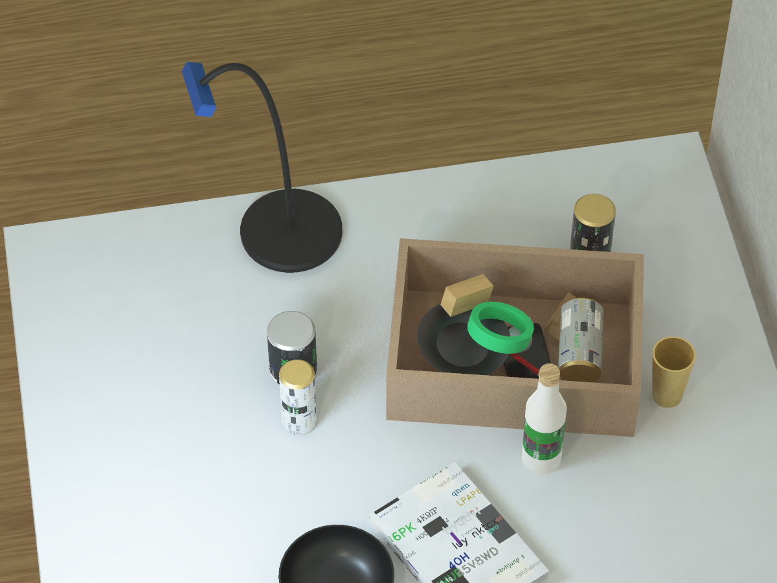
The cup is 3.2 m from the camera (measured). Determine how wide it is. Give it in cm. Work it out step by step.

Depth = 320.0 cm (as stated)
Endpoints: (653, 372), (690, 372)
Apparent size = 690 - 653 = 37 px
Focal length: about 2410 px
True size = depth * apparent size / focal length = 320.0 * 37 / 2410 = 4.9 cm
